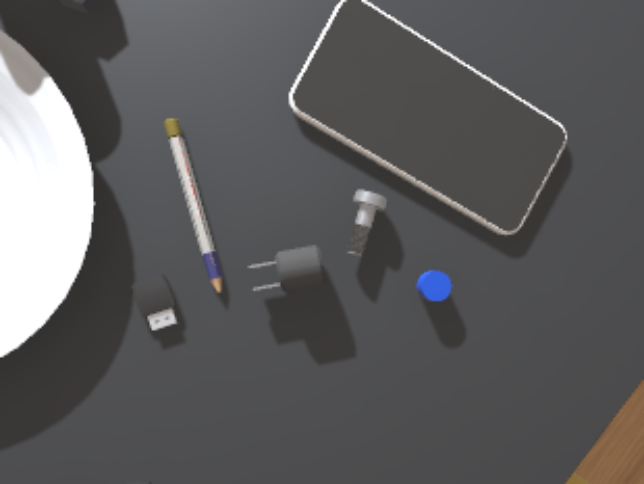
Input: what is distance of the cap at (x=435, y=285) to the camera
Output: 331 mm.
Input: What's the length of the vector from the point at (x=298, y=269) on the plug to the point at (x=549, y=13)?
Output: 222 mm.
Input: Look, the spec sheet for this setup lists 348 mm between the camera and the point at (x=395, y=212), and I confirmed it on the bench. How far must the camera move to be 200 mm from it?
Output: 148 mm.
